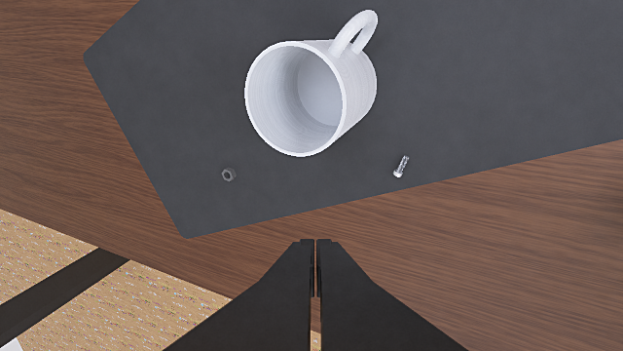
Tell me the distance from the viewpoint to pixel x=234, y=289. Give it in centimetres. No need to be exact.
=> 53 cm
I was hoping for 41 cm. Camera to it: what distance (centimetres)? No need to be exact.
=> 53 cm
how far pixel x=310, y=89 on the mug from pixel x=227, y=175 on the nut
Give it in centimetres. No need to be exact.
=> 17 cm
